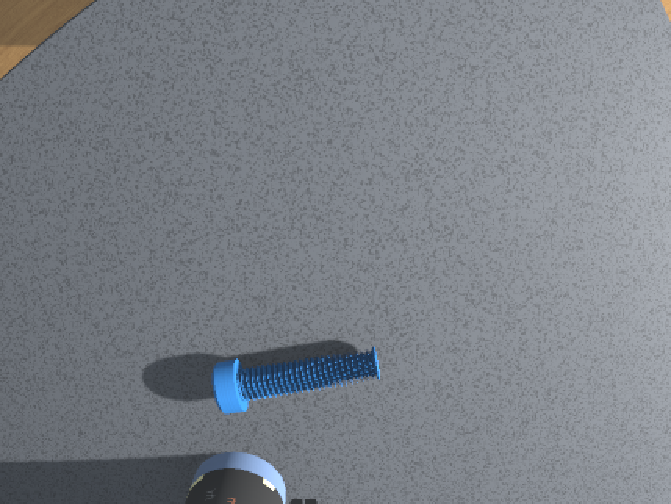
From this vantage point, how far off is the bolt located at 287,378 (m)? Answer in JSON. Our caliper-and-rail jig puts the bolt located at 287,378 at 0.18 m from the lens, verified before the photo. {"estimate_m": 0.18}
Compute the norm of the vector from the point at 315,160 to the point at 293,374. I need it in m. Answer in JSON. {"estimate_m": 0.072}
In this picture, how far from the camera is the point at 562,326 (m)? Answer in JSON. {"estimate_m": 0.192}
